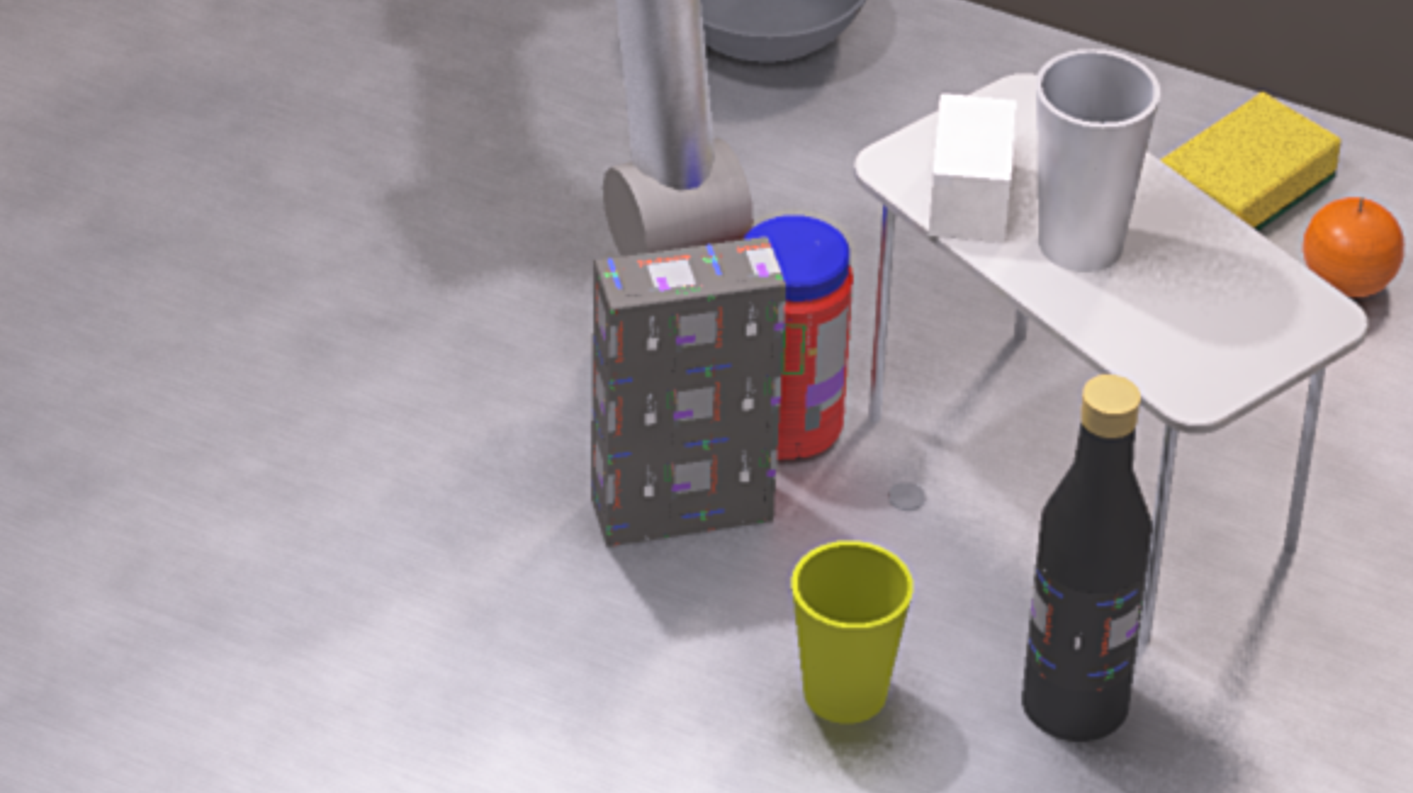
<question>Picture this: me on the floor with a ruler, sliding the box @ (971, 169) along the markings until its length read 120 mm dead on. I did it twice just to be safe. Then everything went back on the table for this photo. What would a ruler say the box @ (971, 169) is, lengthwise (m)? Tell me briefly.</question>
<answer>0.12 m.</answer>
